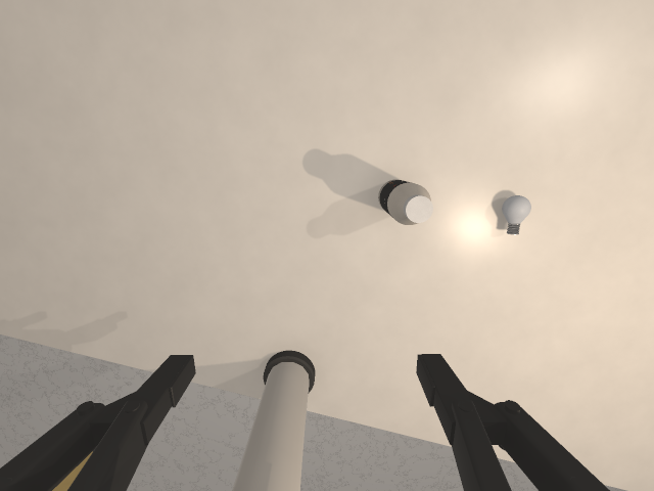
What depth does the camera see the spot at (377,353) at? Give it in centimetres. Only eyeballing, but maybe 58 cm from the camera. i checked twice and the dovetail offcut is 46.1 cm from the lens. 54.8 cm
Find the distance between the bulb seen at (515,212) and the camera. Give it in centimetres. 44.7 cm
